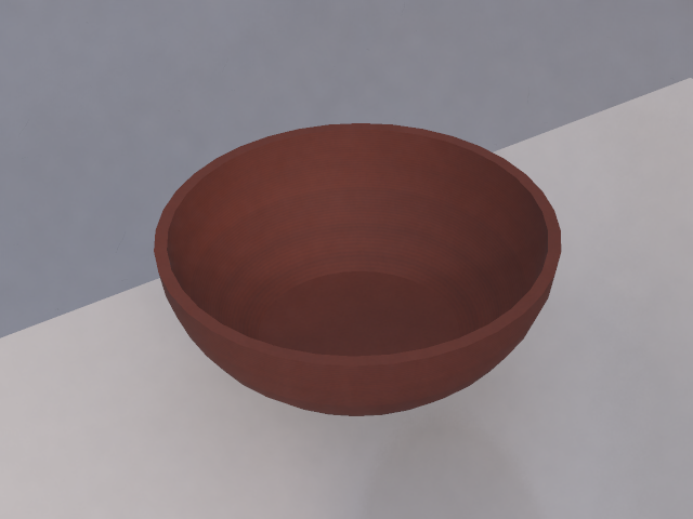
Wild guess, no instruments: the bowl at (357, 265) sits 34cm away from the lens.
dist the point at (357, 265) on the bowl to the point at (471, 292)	3cm
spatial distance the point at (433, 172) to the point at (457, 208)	1cm
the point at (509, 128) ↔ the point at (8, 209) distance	61cm
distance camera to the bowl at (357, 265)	37cm
